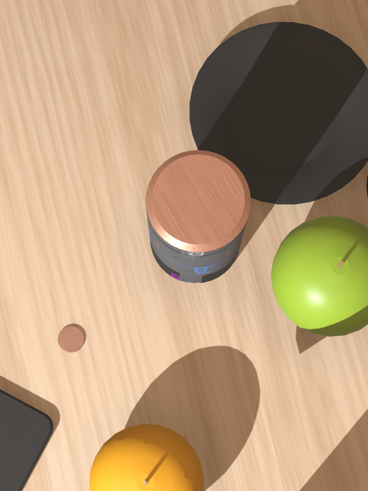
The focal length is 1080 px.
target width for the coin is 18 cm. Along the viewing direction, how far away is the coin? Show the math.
Actual size ≈ 1.9 cm
Opposite edges: (58, 339), (84, 339)
Apparent size = 84 - 58 = 26 px
Depth = focal length * actual size / apparent size = 1080 * 1.9 / 26 = 78.9 cm
